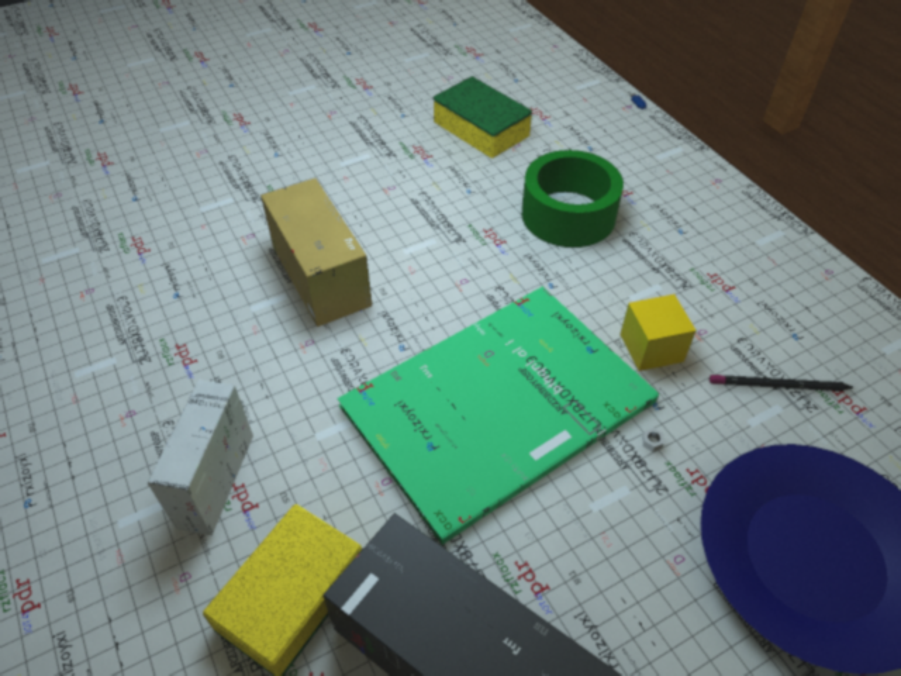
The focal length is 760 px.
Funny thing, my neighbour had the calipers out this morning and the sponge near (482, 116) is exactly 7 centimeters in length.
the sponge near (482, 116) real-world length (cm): 7
